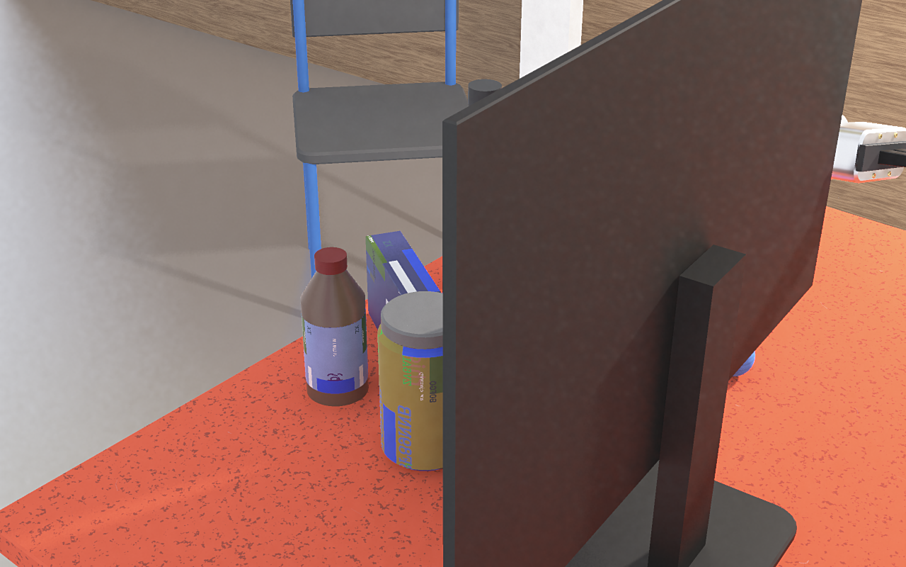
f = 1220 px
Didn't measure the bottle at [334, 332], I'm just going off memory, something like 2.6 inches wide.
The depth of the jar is 40.9 inches.
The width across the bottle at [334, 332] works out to 2.3 inches.
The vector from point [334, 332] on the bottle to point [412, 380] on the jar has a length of 5.1 inches.
